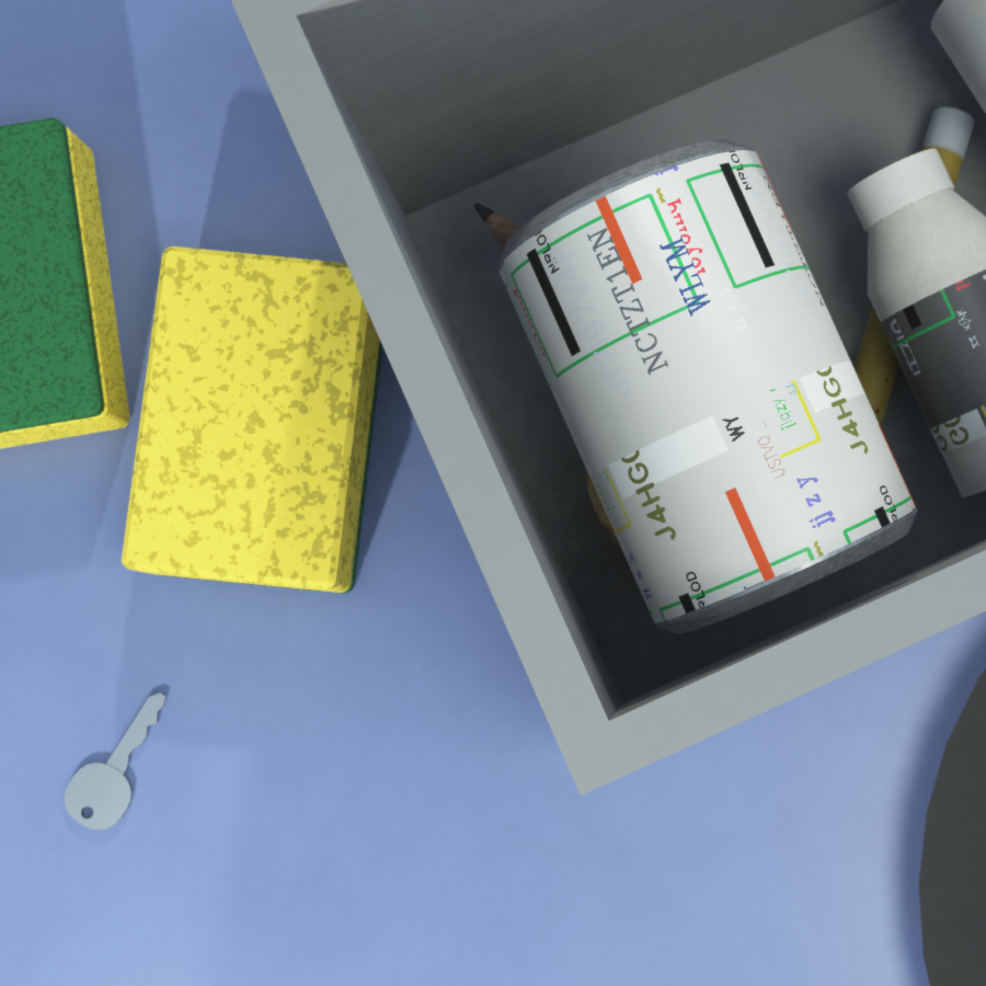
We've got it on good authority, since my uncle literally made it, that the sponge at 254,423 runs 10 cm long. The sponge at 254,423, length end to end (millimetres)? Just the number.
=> 100
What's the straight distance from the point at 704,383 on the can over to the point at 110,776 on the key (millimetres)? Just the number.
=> 252
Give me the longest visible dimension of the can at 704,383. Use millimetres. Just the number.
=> 107
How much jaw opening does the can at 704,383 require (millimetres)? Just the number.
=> 71
